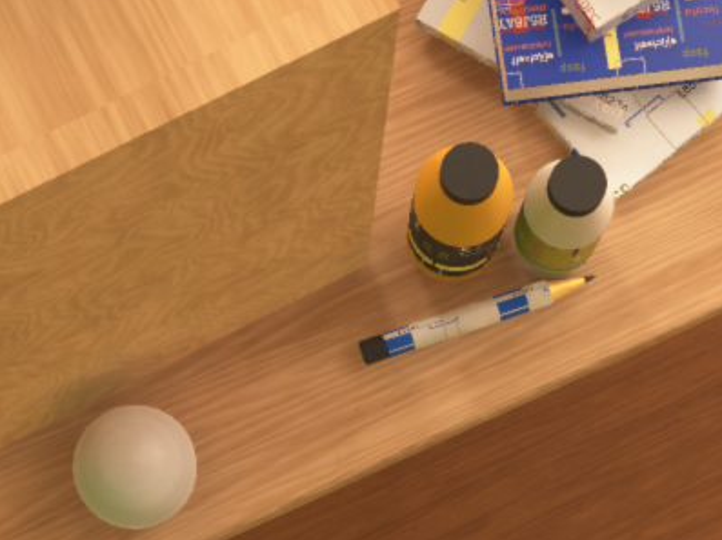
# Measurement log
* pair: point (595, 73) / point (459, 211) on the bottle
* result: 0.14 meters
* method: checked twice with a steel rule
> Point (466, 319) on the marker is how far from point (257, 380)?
roughly 0.12 meters
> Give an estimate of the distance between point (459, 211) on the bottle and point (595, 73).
0.14 meters
